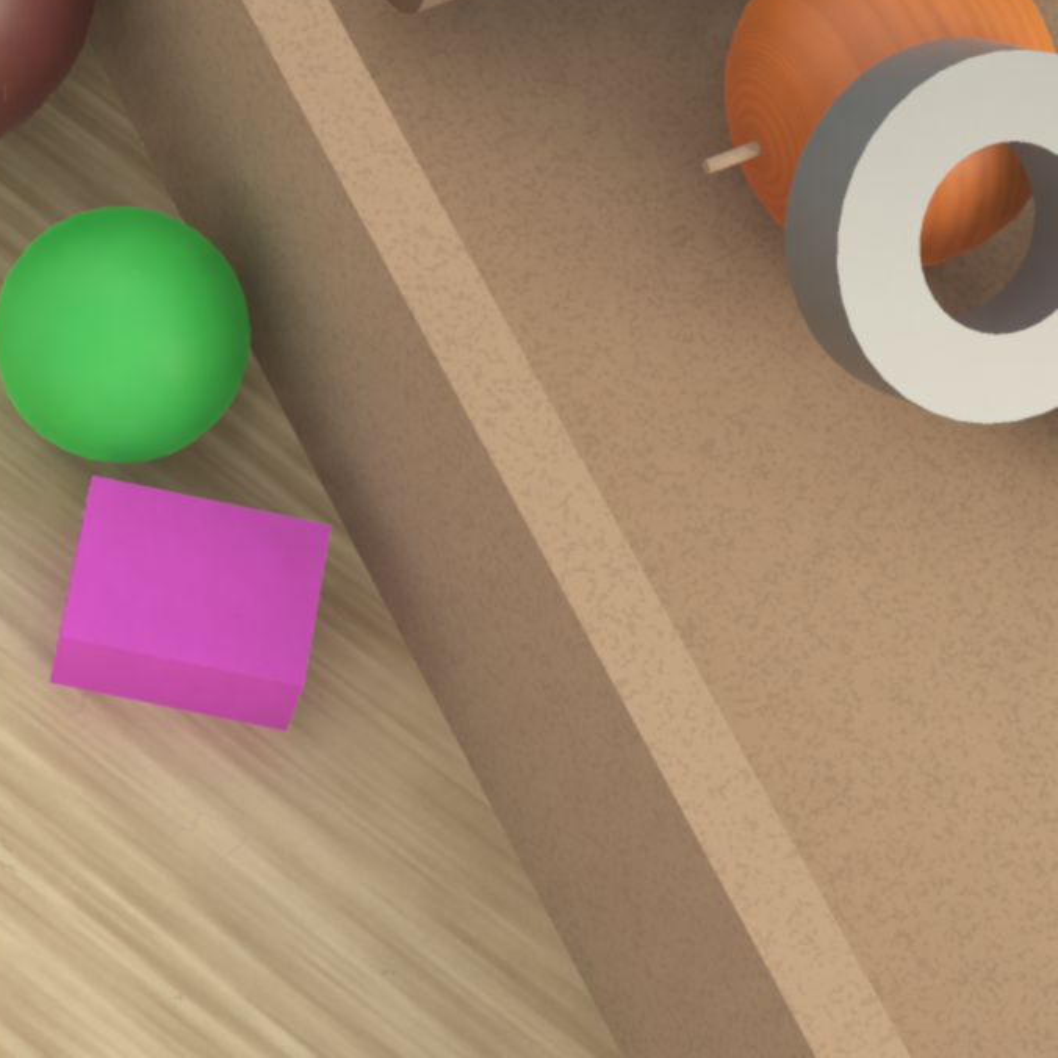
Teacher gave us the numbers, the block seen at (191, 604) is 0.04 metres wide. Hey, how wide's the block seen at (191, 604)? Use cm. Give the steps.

Physical size = 4.0 cm (given)
No estimate is needed, so the answer is 4.0 cm.
